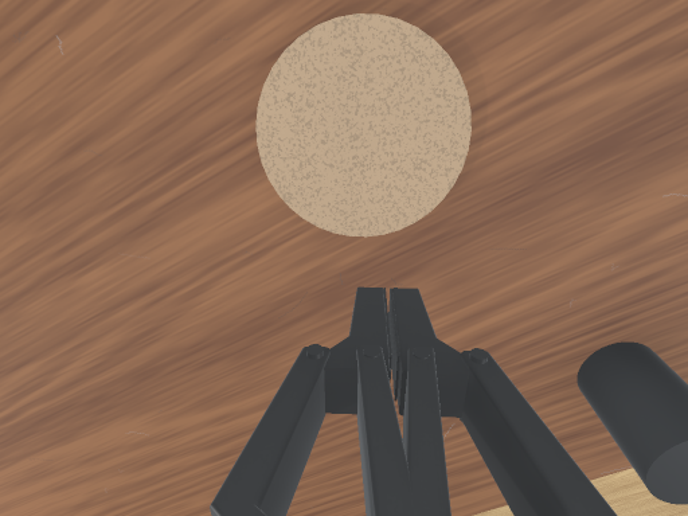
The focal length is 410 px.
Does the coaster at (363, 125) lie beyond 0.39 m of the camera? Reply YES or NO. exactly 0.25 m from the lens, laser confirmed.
NO
